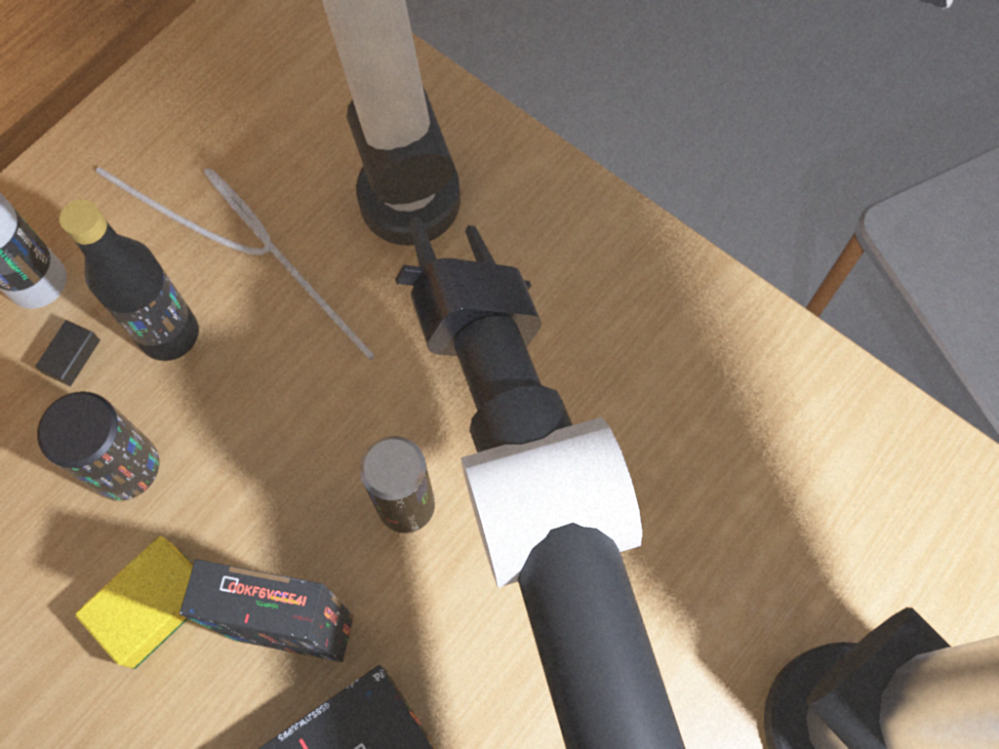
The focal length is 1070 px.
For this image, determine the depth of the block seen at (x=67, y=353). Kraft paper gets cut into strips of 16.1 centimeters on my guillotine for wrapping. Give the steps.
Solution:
Real size ≈ 3.7 cm
Opposite edges: (51, 342), (85, 363)
Size in pixels = sqrt((85 - 51)^2 + (363 - 342)^2) = 40 px
Distance from the camera = focal length * real size / size in pixels = 1070 * 3.7 / 40 = 99.0 cm
